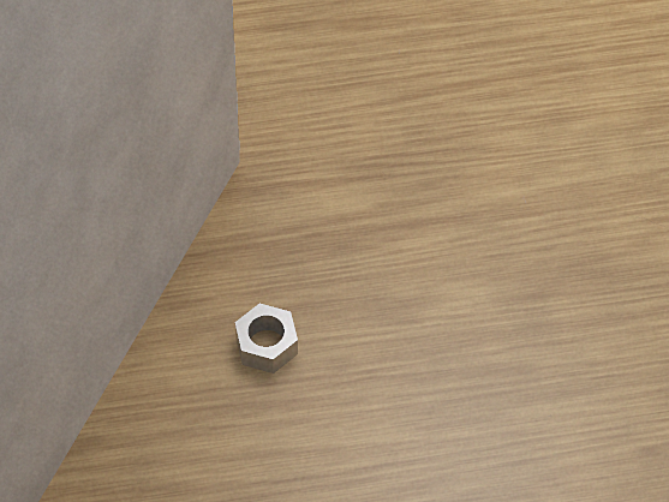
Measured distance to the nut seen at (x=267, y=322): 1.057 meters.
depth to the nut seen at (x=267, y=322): 1.057 meters
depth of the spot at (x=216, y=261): 1.085 meters
